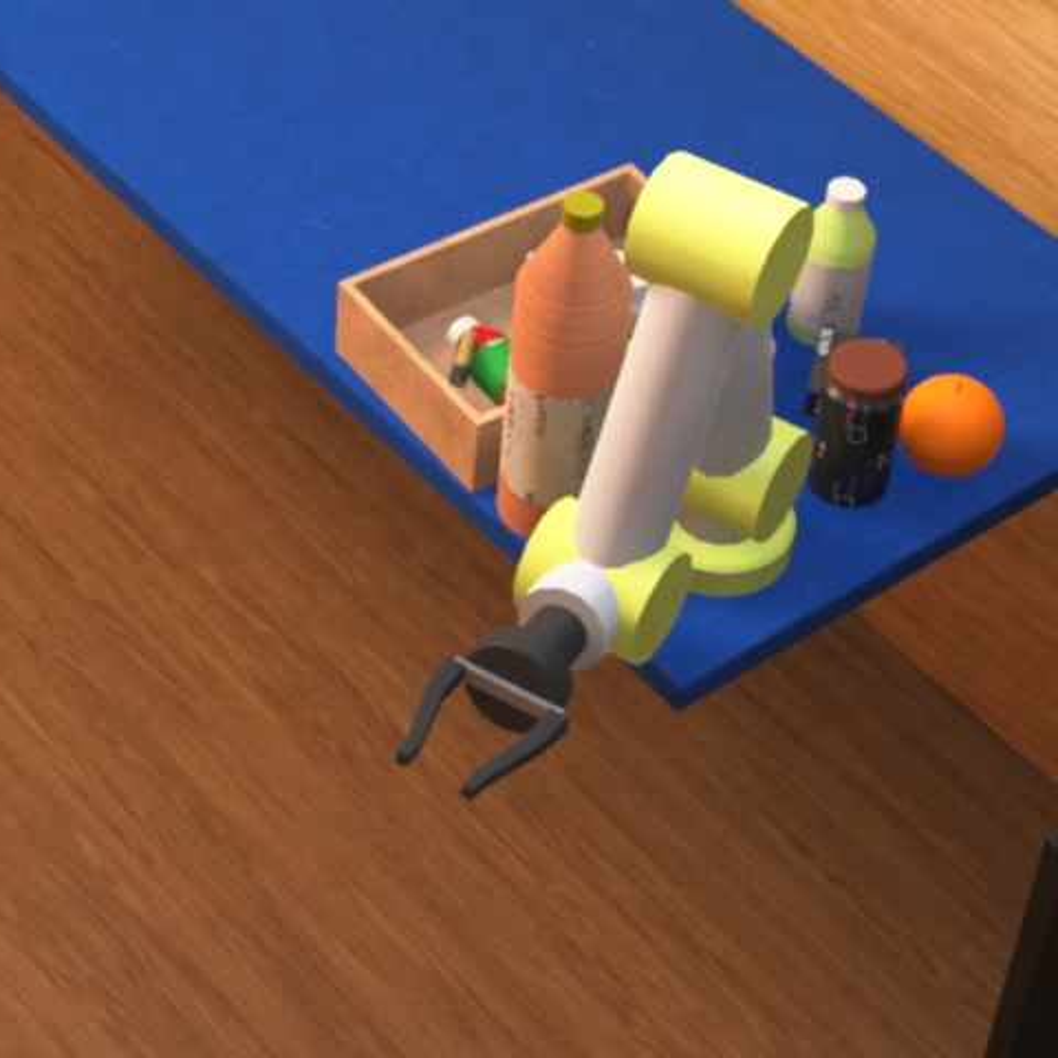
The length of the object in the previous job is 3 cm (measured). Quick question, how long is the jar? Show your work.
Depth ≈ 255.6 cm
Edges: (842, 507), (873, 341)
Size in the image = √((873 − 842)² + (507 − 341)²) = 169 px
Focal length ≈ 3240 px
Real size = depth × size in the image / focal length = 255.6 × 169 / 3240 = 13.3 cm
